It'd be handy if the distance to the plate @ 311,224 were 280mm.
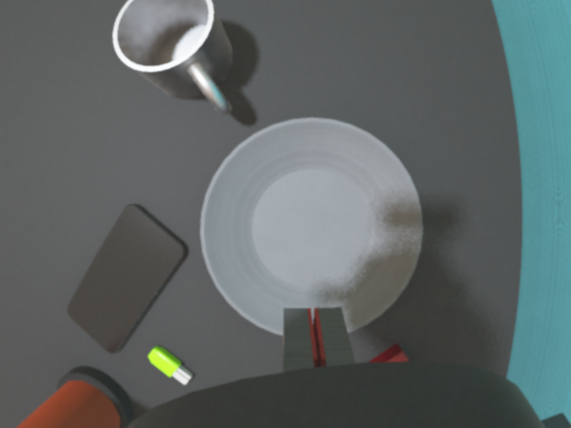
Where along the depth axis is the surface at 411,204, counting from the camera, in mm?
253mm.

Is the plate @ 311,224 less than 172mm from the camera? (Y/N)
N.

